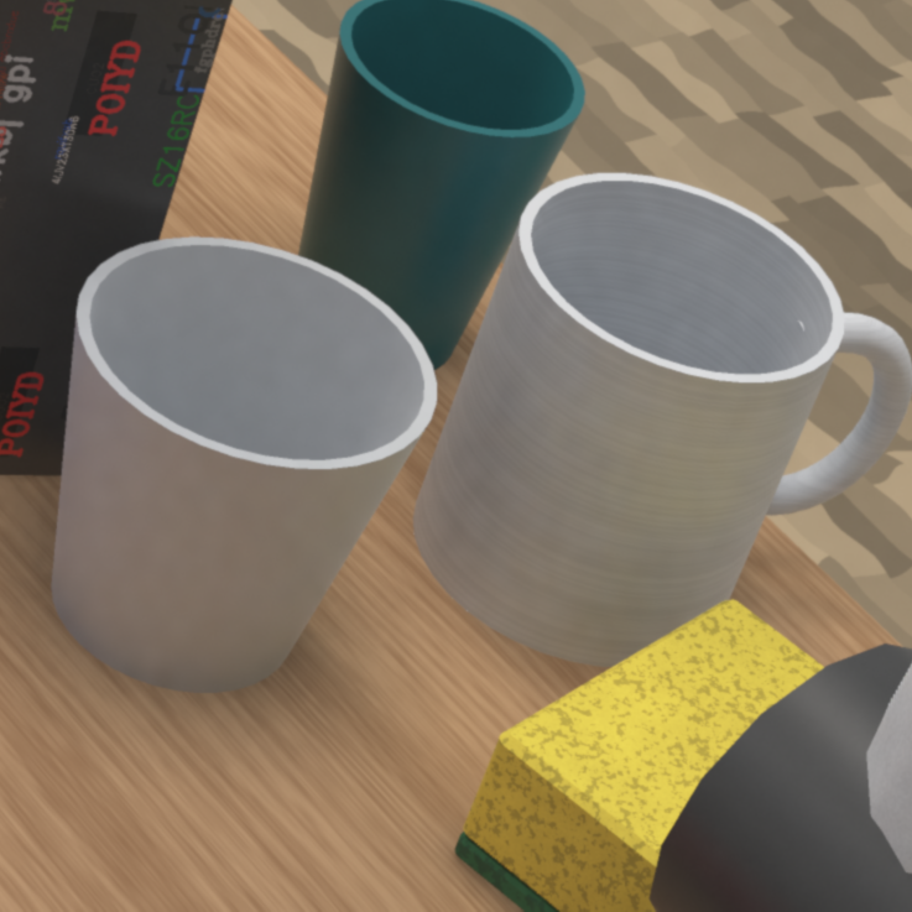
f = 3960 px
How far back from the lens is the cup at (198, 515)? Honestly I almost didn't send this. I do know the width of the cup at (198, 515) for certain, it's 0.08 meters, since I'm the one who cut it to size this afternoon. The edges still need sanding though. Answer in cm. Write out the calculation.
Real size ≈ 8.0 cm (your figure)
Endpoints: (63, 452), (392, 482)
Size in the image = sqrt((392 - 63)^2 + (482 - 452)^2) = 330 px
Depth = focal length * real size / size in the image = 3960 * 8.0 / 330 = 96.0 cm
